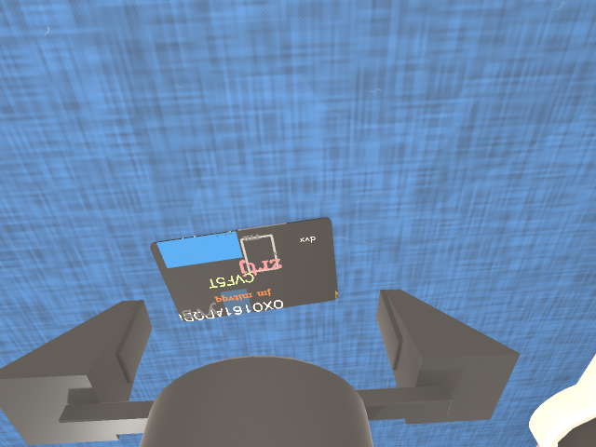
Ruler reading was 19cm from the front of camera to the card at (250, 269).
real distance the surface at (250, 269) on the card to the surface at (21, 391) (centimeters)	10
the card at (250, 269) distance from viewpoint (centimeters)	19
